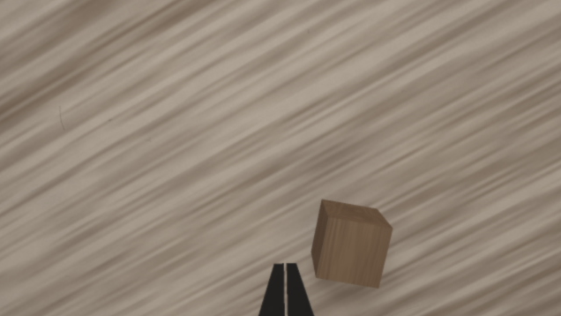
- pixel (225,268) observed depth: 20.8 centimetres
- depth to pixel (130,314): 21.3 centimetres
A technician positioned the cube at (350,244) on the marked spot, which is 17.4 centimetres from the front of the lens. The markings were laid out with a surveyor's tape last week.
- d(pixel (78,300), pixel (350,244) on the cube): 15.2 centimetres
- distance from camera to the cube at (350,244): 17.4 centimetres
